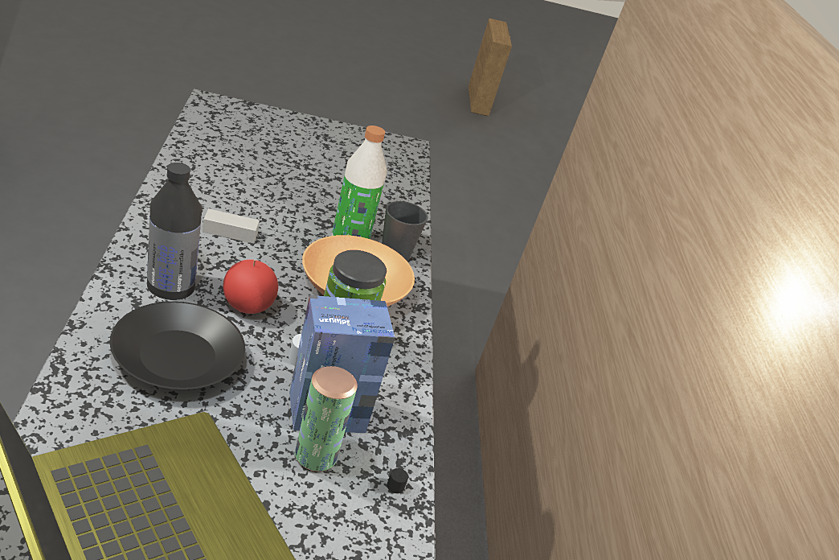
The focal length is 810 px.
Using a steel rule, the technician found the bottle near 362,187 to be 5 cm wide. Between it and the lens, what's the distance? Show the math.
Real size ~ 5.0 cm, as given
Opposite edges: (344, 178), (382, 187)
Apparent size = sqrt((382 - 344)**2 + (187 - 178)**2) = 39 px
Depth = focal length * real size / apparent size = 810 * 5.0 / 39 = 103.8 cm
